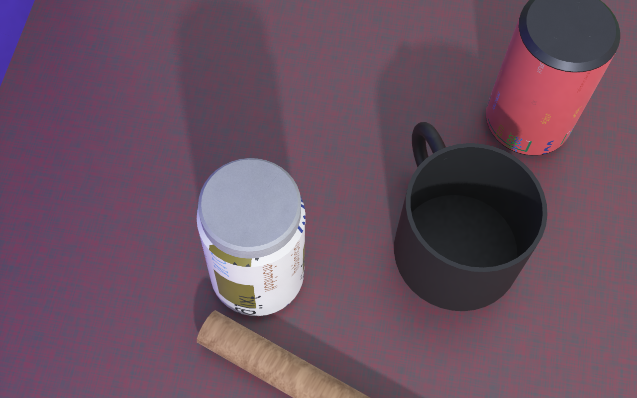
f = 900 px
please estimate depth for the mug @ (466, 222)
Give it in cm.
65.3 cm
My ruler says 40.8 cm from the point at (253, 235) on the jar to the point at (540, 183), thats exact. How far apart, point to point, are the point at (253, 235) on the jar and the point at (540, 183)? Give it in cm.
40.8 cm
